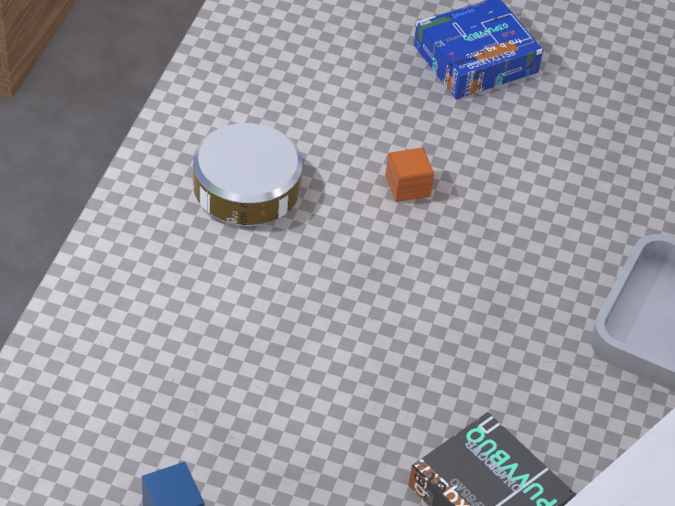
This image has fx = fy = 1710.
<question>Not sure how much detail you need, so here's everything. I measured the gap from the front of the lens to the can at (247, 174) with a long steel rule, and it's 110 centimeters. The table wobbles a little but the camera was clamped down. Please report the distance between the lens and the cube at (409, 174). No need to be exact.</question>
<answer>~112 centimeters</answer>
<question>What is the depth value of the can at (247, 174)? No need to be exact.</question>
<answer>110 centimeters</answer>
